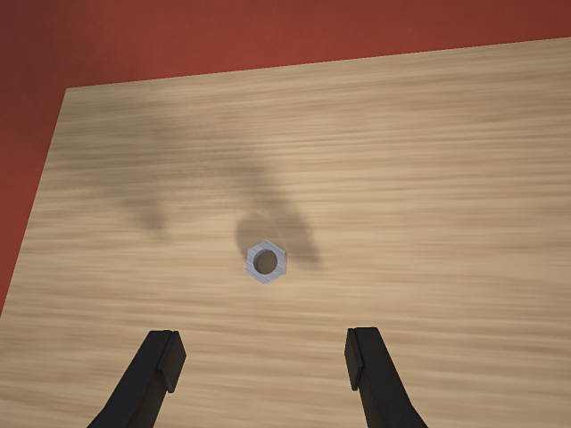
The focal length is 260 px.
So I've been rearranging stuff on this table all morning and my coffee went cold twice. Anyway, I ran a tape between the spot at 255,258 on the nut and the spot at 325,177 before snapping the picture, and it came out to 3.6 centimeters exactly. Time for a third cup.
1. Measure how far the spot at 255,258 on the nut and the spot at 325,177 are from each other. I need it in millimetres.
36 millimeters
